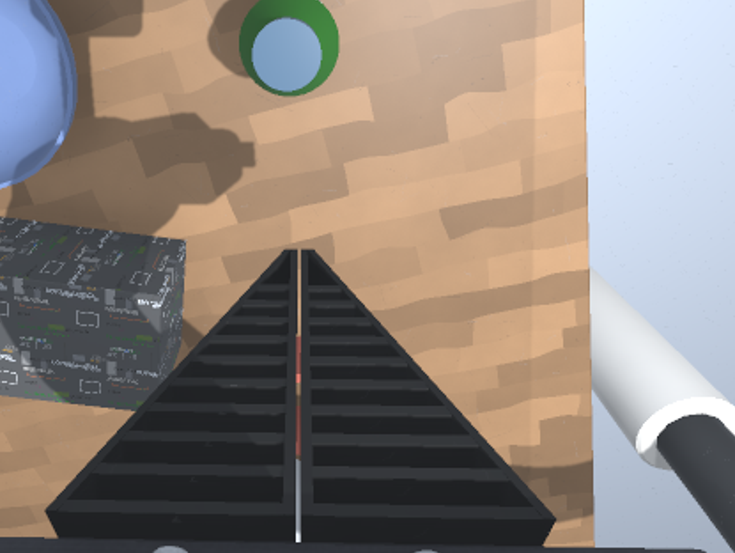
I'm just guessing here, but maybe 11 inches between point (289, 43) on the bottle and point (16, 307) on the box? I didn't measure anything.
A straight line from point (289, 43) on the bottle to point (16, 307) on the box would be 10.2 inches long.
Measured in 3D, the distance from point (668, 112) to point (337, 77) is 42.4 inches.
